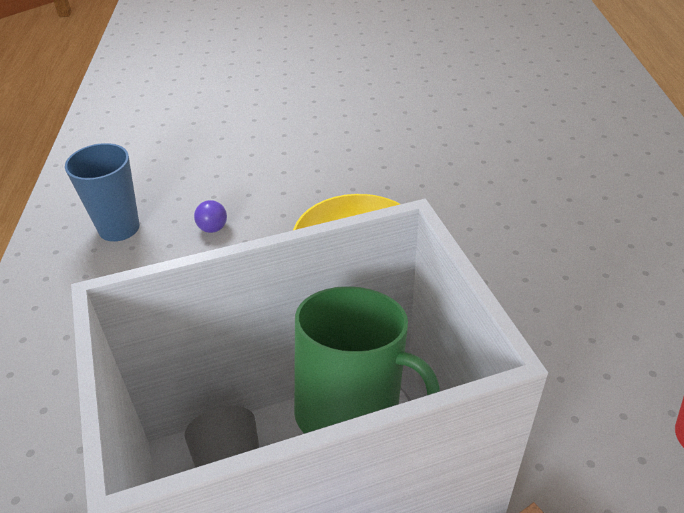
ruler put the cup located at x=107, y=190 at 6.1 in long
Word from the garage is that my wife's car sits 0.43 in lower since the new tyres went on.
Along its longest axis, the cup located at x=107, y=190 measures 6.1 in.
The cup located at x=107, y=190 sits 40.2 in from the camera.
